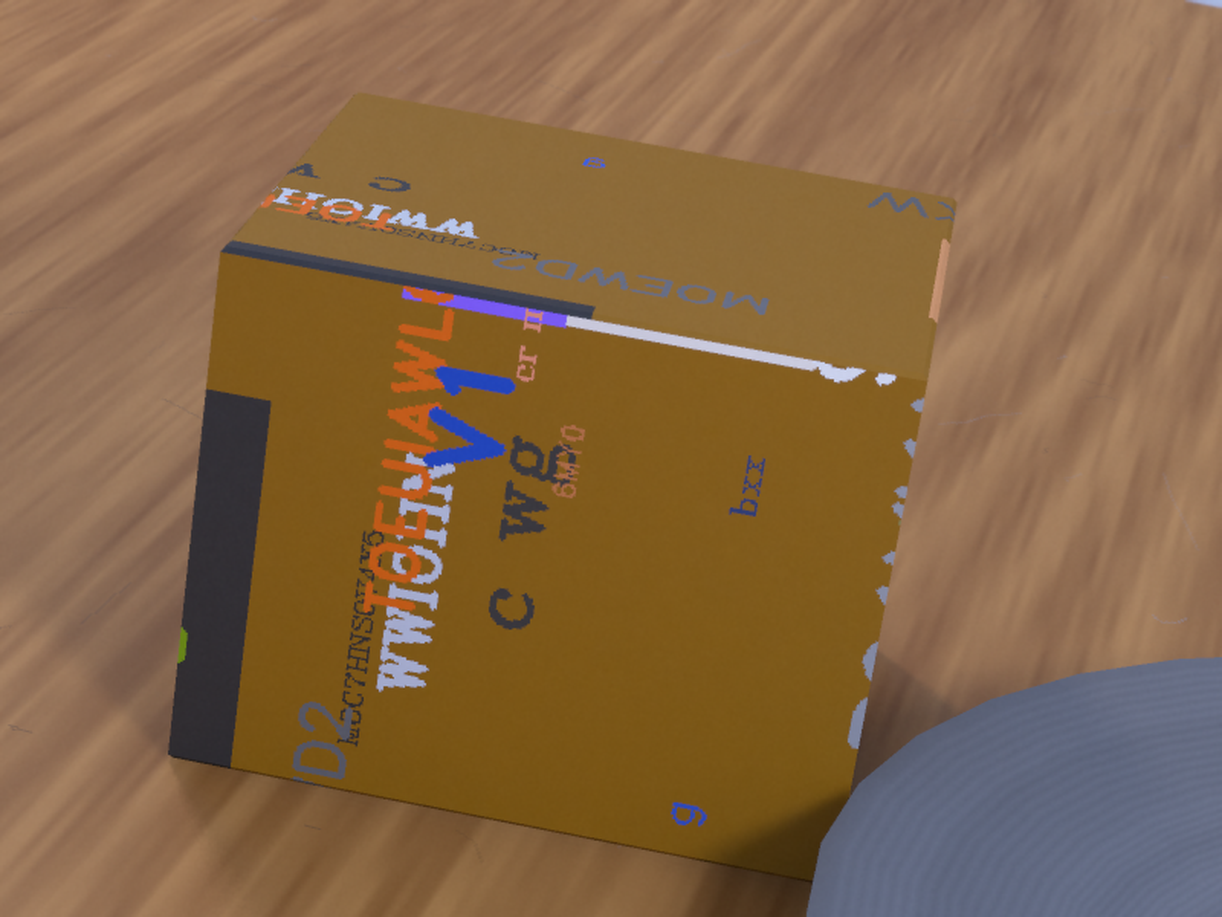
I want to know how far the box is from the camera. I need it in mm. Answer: about 501 mm
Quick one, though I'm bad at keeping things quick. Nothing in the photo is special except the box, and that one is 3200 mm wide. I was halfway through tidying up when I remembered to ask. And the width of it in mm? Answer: I think there's been a mix-up: it looks like 105 mm, not 3200 mm.
